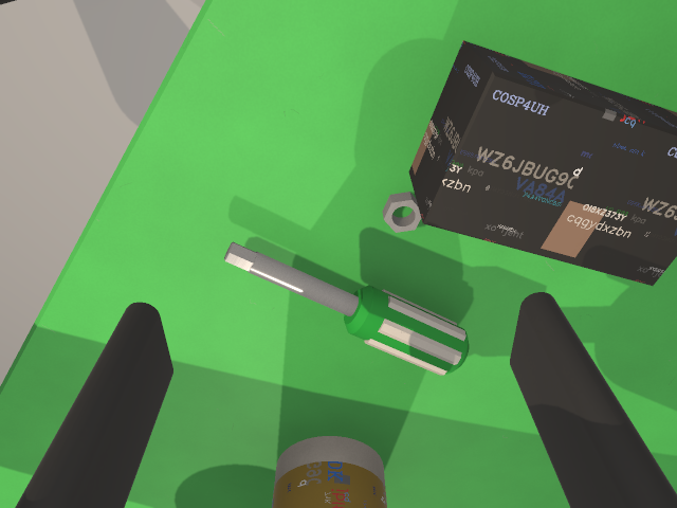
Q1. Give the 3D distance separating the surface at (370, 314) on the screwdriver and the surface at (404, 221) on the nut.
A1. Around 3.8 centimeters

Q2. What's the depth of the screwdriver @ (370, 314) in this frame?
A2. Around 19.9 centimeters

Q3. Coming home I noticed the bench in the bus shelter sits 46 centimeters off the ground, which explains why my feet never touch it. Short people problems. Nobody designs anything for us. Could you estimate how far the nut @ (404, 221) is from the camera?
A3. Around 19.6 centimeters

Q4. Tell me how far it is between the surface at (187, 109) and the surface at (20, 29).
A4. Around 83.8 centimeters

